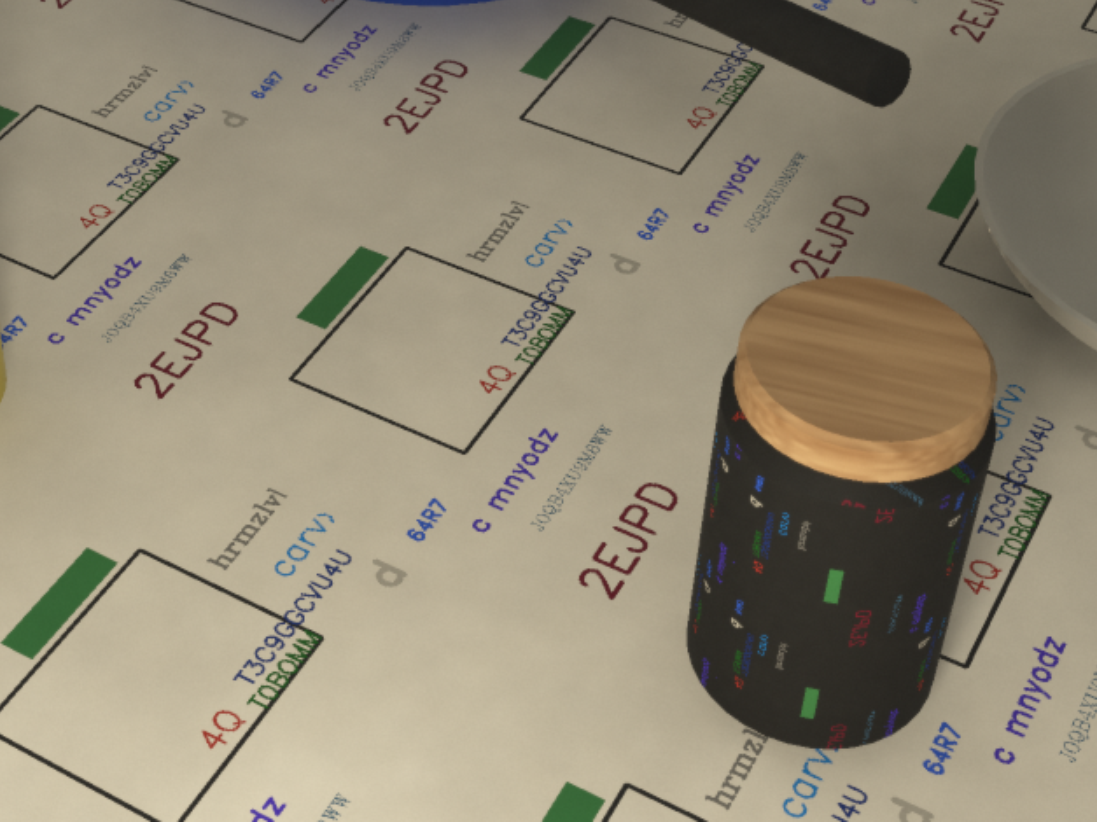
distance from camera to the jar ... 57.7 cm
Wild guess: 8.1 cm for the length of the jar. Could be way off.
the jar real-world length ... 14 cm
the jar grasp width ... 7.1 cm
